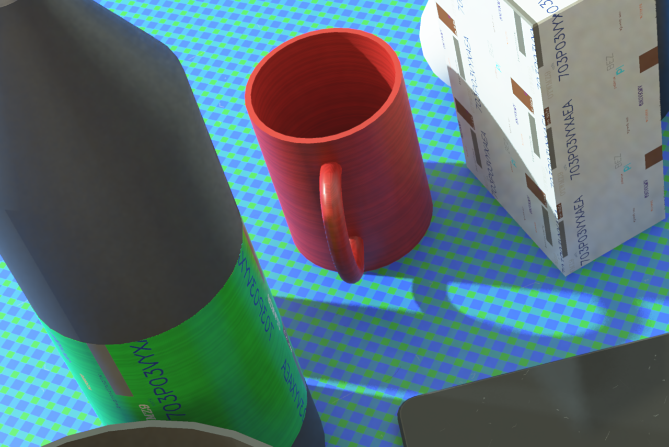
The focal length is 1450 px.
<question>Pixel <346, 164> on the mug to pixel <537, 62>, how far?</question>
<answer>About 11.6 centimetres.</answer>
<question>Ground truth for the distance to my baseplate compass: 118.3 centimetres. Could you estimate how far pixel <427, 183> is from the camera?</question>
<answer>About 74 centimetres.</answer>
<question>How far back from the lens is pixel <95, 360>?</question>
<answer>About 54.9 centimetres.</answer>
